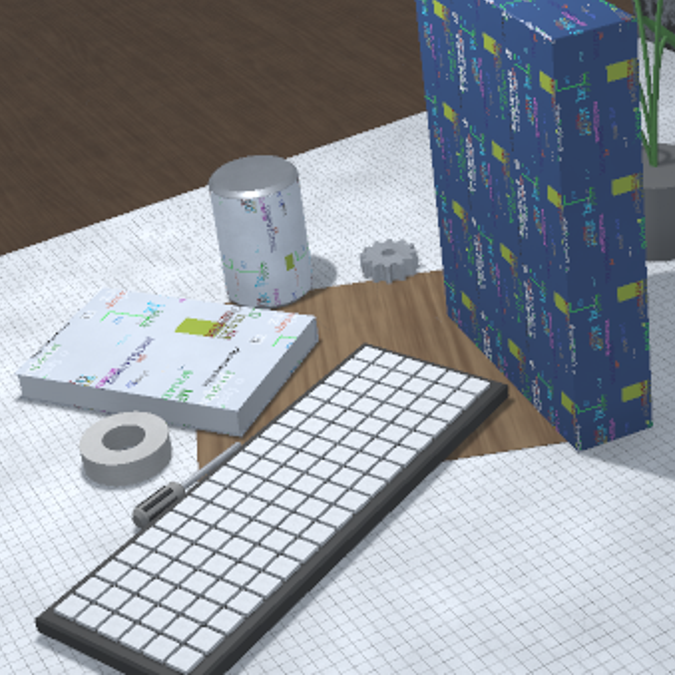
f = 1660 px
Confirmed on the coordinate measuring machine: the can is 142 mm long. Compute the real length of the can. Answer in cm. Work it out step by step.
Real span ≈ 14.2 cm (given)
So the length is 14.2 cm.
